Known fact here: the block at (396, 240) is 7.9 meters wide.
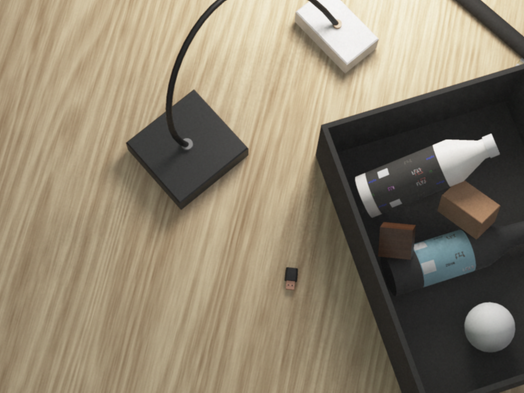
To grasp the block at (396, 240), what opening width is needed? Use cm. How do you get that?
7.9 meters can't be right, so I'll go by the picture.
Distance from the camera ≈ 140.5 cm
Edges: (379, 239), (413, 242)
Apparent size = sqrt((413 - 379)^2 + (242 - 239)^2) = 34 px
Focal length ≈ 1060 px
Real size = distance from the camera * apparent size / focal length = 140.5 * 34 / 1060 = 4.5 cm
